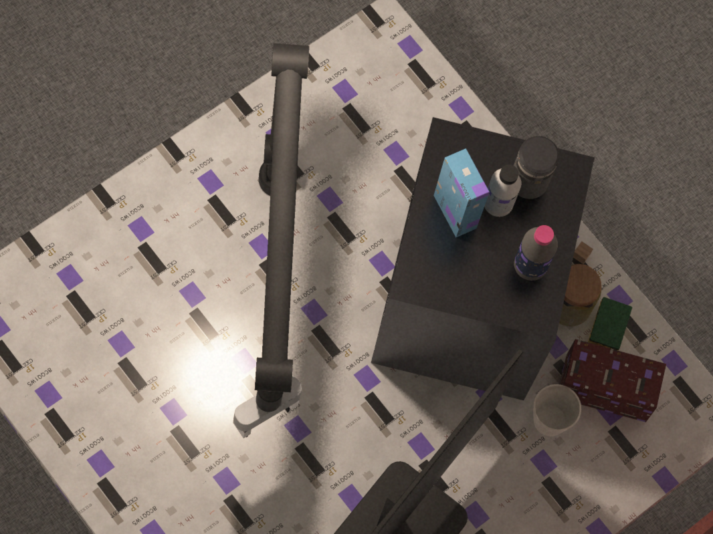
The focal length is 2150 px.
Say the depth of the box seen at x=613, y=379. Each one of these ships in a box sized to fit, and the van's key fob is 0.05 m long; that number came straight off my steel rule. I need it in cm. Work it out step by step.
Physical size ≈ 17.4 cm
Opposite edges: (563, 367), (659, 393)
Apparent size = sqrt((659 - 563)^2 + (393 - 367)^2) = 99 px
Depth = focal length * physical size / apparent size = 2150 * 17.4 / 99 = 377.9 cm
